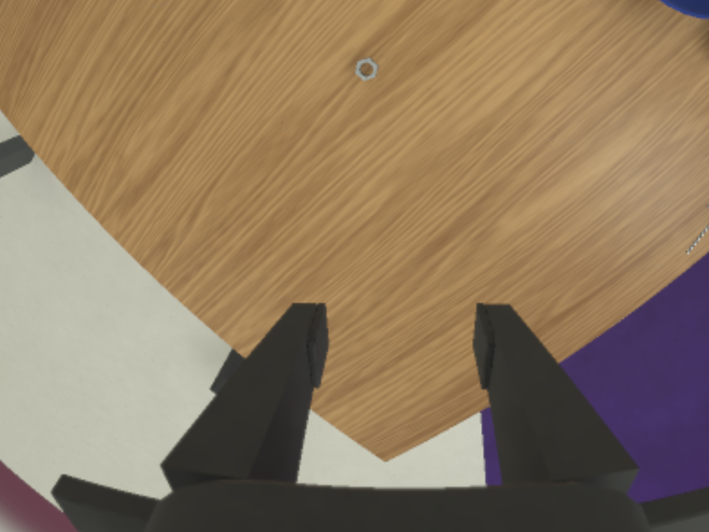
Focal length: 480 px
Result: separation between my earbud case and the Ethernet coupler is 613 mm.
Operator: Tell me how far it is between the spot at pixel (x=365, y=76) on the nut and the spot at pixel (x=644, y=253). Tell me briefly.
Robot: Just about 301 mm.
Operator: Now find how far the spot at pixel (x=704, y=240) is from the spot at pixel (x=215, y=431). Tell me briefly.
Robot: Estimated: 466 mm.
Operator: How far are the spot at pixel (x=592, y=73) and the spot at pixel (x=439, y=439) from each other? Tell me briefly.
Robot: Roughly 1762 mm in a straight line.
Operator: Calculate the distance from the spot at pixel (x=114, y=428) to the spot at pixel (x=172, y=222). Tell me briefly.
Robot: About 2284 mm, straight-line.
